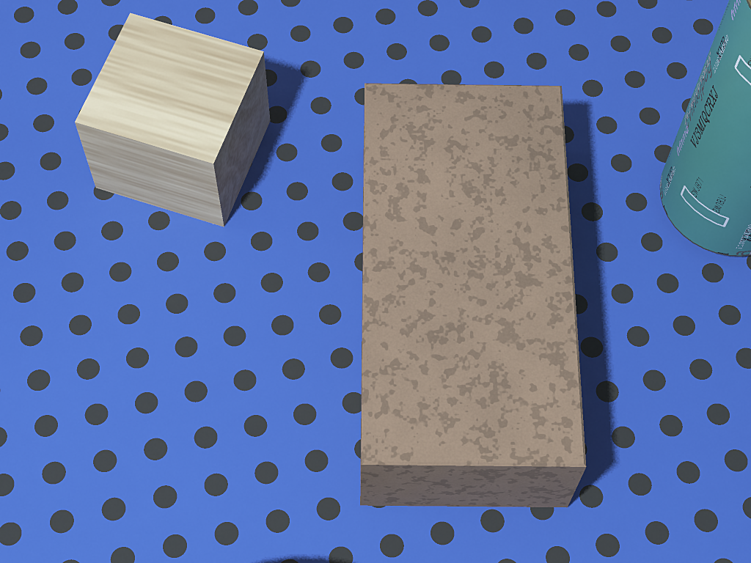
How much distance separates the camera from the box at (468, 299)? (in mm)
469mm

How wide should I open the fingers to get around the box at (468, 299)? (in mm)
70mm

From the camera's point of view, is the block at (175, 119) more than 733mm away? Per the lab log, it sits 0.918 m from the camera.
Yes

